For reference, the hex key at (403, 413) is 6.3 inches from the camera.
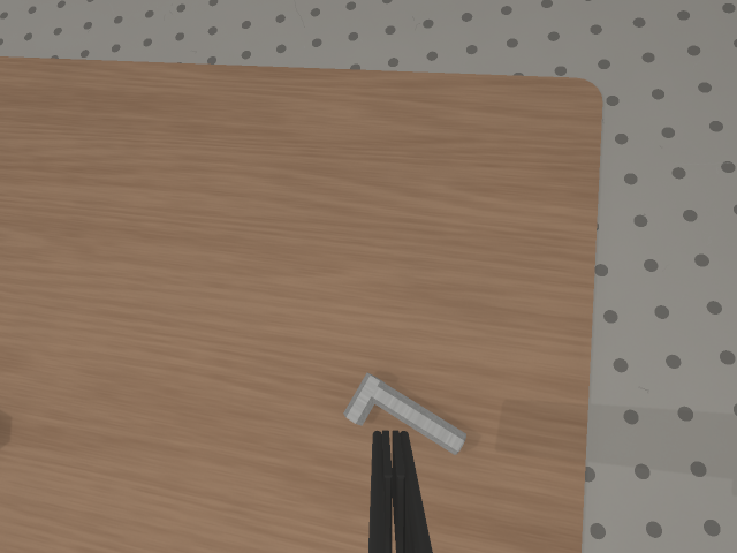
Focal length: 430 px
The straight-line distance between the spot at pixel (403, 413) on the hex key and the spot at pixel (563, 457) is 2.4 inches.
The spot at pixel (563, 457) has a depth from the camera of 6.1 inches.
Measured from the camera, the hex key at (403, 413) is 6.3 inches away.
